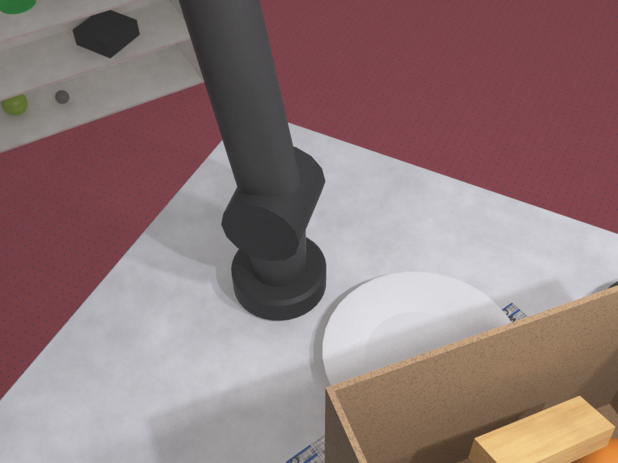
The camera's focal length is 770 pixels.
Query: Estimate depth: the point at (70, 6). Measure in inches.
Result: 84.9 inches
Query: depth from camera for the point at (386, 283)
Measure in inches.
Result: 32.7 inches
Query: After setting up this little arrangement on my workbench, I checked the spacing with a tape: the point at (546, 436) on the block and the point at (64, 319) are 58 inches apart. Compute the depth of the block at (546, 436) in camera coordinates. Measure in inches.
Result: 22.2 inches
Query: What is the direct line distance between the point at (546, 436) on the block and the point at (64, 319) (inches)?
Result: 58 inches
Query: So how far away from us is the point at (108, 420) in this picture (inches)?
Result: 28.3 inches
